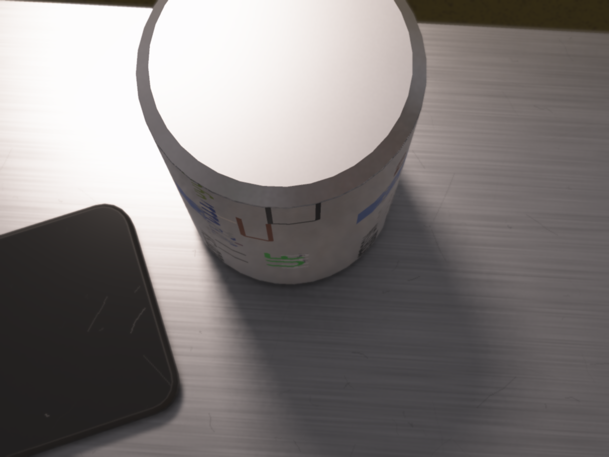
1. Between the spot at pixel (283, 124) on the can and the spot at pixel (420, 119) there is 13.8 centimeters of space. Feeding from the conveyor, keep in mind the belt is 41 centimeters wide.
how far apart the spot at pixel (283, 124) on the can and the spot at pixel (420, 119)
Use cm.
You said it's 13.8 cm.
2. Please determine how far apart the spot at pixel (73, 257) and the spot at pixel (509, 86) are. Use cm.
18.5 cm
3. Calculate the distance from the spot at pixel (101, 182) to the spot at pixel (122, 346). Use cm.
Straight line: 6.8 cm.
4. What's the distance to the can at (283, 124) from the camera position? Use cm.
That's 25.5 cm.
